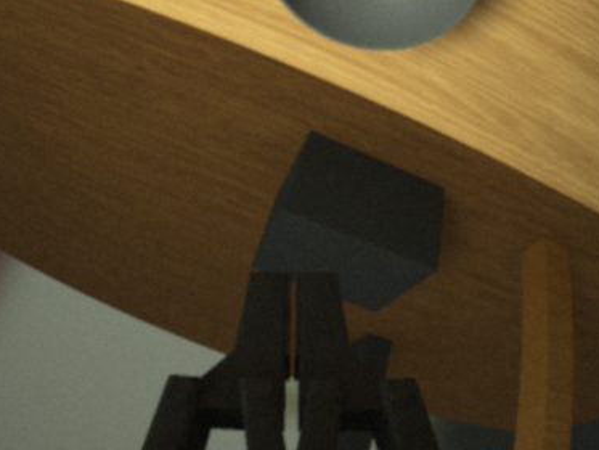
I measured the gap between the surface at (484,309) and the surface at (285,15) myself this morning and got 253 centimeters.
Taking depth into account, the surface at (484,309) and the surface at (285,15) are 253 centimeters apart.
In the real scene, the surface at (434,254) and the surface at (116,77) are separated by 145 centimeters, point to point.
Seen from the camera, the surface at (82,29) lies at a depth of 152 centimeters.
